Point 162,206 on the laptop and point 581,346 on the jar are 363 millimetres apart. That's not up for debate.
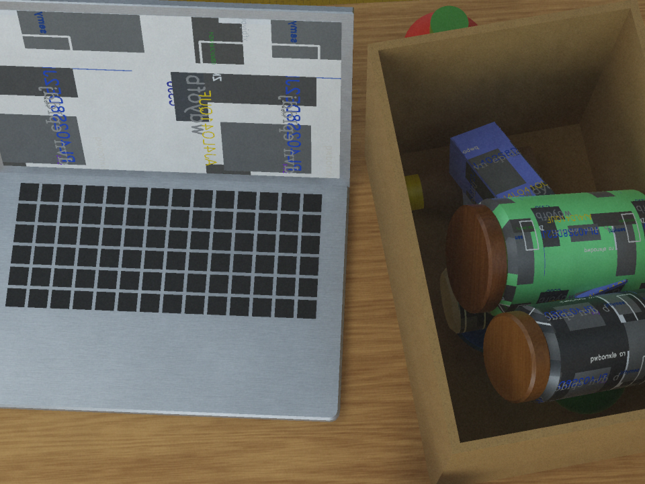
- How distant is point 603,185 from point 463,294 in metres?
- 0.196 metres
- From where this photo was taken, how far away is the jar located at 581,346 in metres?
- 0.737 metres
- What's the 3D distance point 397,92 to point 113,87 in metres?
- 0.202 metres
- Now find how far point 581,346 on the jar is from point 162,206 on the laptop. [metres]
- 0.363 metres
